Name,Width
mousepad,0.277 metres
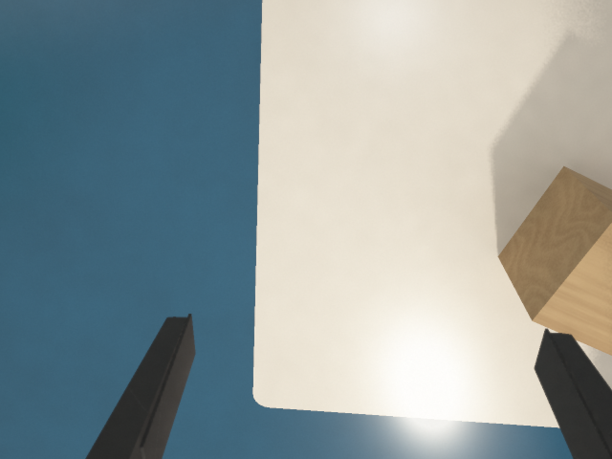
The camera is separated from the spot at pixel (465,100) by 0.251 metres.
